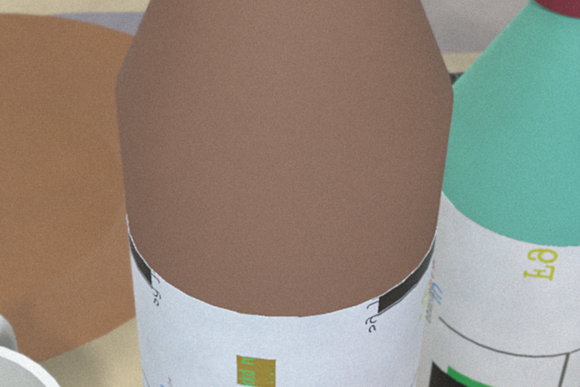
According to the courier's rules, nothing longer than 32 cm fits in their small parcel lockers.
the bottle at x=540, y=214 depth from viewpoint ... 31.9 cm.
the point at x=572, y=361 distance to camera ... 36.1 cm.
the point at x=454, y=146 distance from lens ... 32.8 cm.
